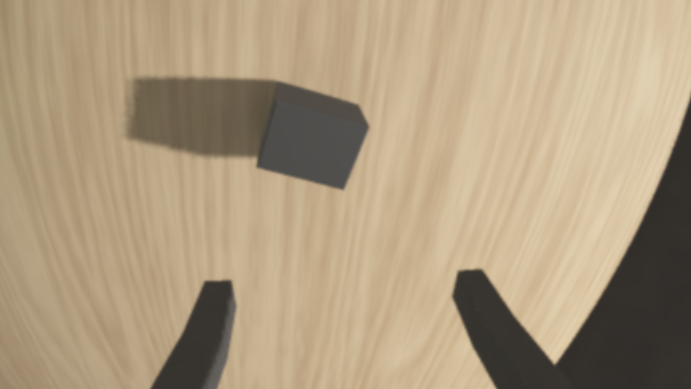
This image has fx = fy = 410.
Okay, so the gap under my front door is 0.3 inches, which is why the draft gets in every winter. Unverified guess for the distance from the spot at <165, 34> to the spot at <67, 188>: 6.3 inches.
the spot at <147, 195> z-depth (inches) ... 9.6
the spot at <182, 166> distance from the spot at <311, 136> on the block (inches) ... 3.6
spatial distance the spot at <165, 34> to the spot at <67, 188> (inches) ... 5
